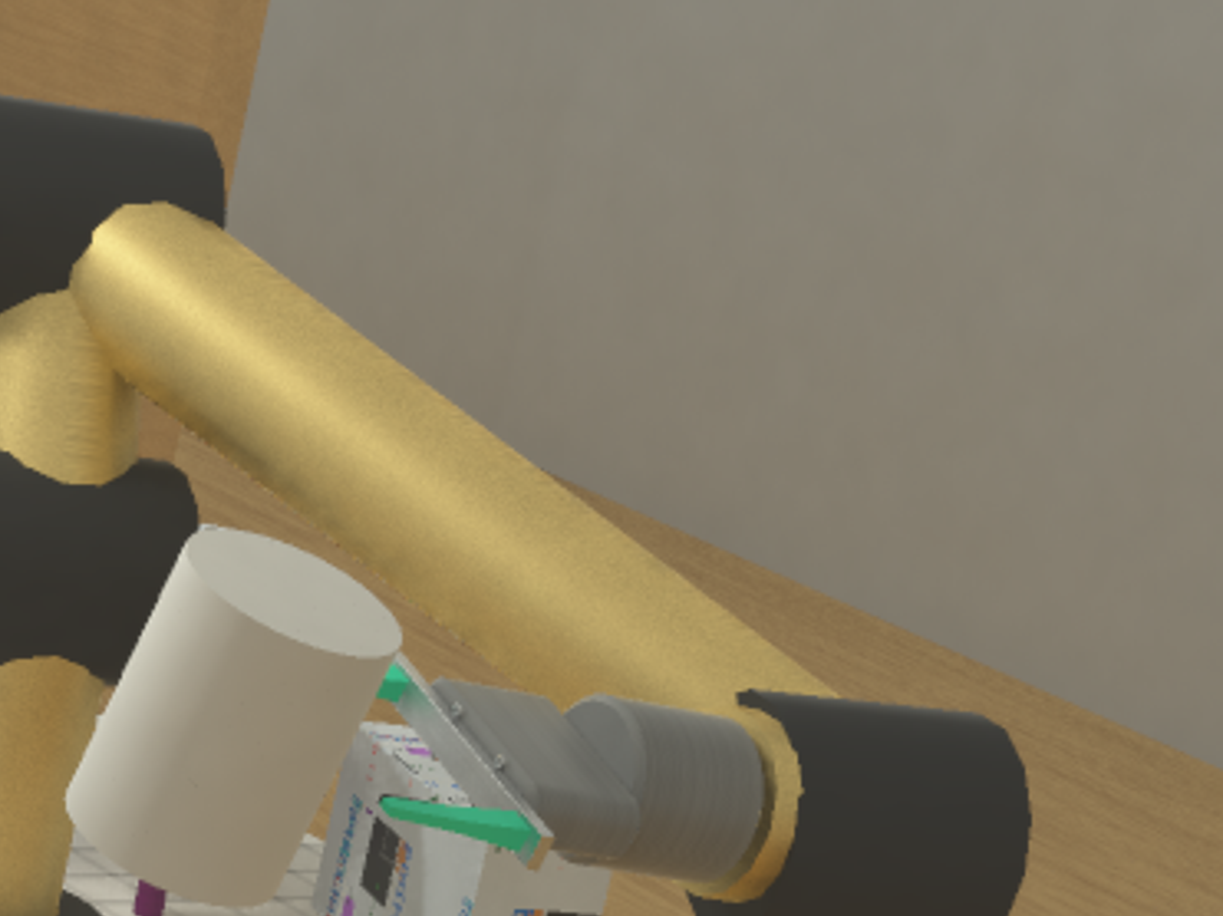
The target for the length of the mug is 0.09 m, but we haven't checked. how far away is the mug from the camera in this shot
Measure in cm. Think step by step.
Physical size ≈ 12.8 cm
Edges: (149, 882), (312, 555)
Size in pixels = √((312 − 149)² + (882 − 555)²) = 365 px
Focal length ≈ 5020 px
Depth = focal length × physical size ÷ size in pixels = 5020 × 12.8 ÷ 365 = 176.0 cm
